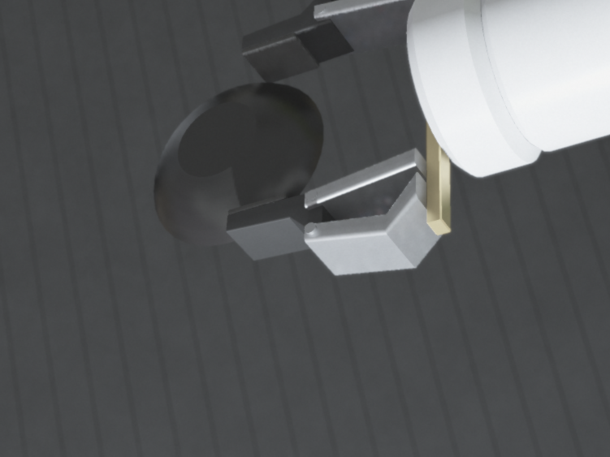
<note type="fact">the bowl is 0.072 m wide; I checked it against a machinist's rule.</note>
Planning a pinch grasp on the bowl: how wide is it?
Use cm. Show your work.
Physical size = 7.2 cm (your figure)
No estimate is needed, so the answer is 7.2 cm.
